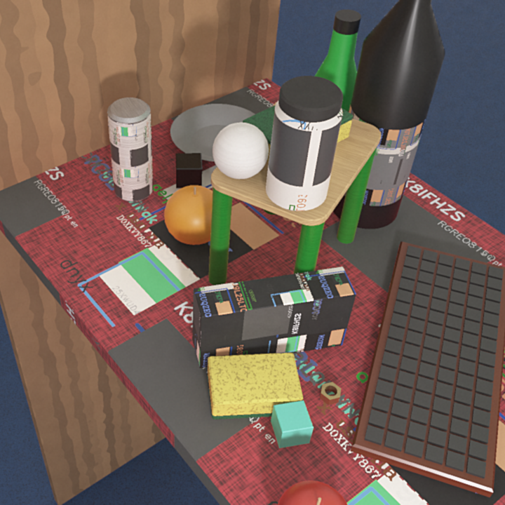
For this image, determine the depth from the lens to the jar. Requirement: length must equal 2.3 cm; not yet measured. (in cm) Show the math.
Real size ~ 12.8 cm
Edges: (294, 210), (313, 76)
Size in pixels = sqrt((313 - 294)**2 + (210 - 76)**2) = 135 px
Focal length ~ 710 px
Depth = focal length * real size / size in pixels = 710 * 12.8 / 135 = 67.3 cm
